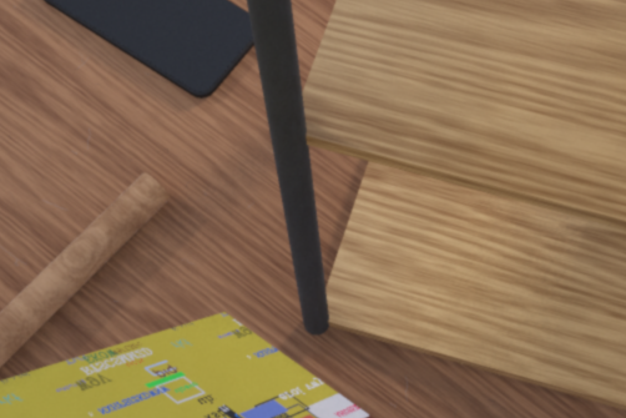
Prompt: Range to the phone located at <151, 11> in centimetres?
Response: ~96 centimeters

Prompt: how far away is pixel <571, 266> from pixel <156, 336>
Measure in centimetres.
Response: ~39.6 centimeters

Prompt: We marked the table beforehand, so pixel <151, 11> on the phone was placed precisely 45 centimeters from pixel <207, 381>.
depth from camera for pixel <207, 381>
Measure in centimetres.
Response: ~48.5 centimeters

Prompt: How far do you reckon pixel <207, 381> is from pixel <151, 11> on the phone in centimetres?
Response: 45 centimeters

